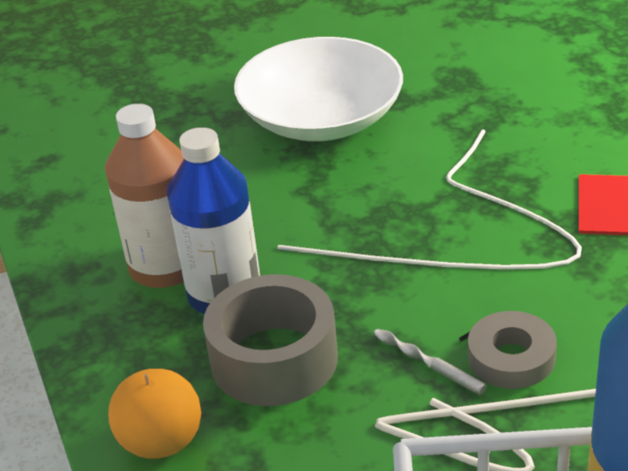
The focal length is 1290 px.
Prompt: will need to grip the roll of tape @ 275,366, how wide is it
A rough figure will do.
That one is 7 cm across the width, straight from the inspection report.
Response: 7 cm

